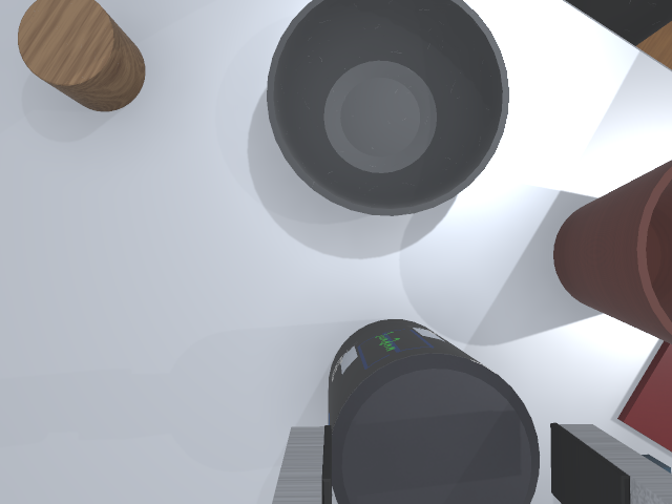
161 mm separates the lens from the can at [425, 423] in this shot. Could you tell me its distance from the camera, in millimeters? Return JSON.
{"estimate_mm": 161}

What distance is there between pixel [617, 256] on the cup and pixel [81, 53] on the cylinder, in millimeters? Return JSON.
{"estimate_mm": 207}

